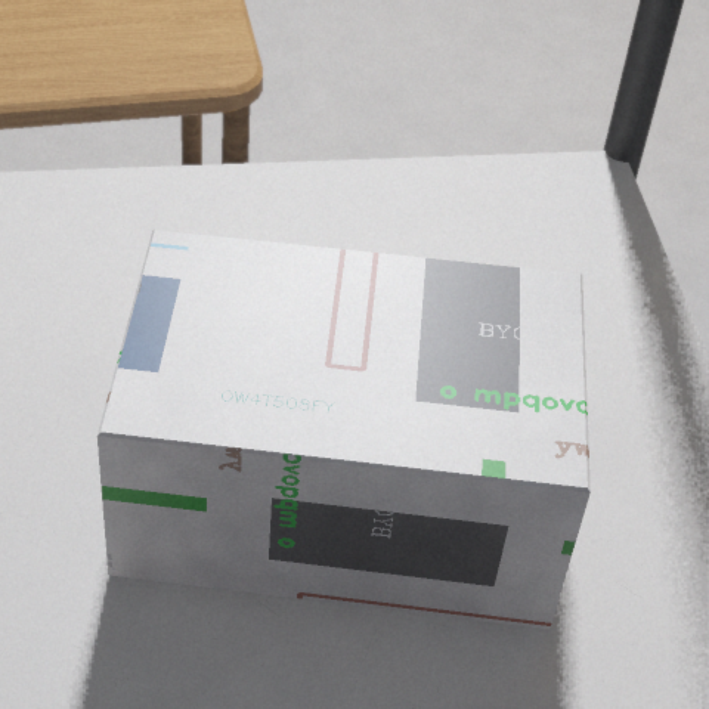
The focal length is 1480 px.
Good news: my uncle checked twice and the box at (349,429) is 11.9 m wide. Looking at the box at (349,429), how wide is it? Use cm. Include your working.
11.9 m can't be right, so I'll go by the picture.
Distance: about 36.4 cm
Opposite edges: (107, 400), (589, 454)
Span in pixels = sqrt((589 - 107)^2 + (454 - 400)^2) = 485 px
Physical span = distance * span in pixels / focal length = 36.4 * 485 / 1480 = 11.9 cm
